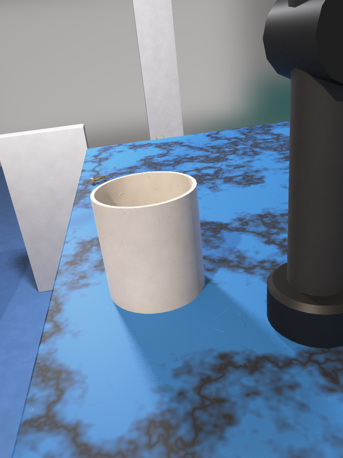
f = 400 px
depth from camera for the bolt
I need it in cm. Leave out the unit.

65.7

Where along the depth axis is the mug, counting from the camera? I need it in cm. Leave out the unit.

29.7

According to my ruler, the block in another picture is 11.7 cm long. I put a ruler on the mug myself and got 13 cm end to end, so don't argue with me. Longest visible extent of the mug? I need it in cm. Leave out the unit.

13

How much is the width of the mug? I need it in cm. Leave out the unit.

8.5

